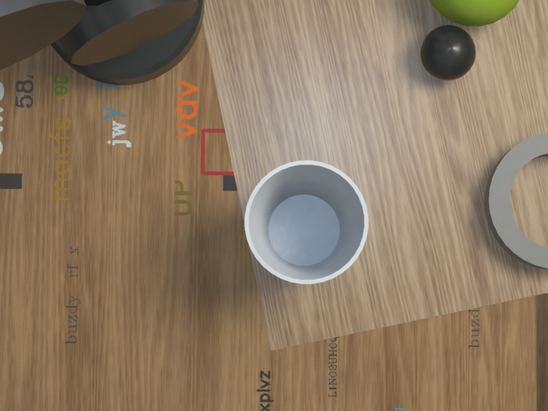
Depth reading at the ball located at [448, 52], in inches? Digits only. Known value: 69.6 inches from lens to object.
69.6
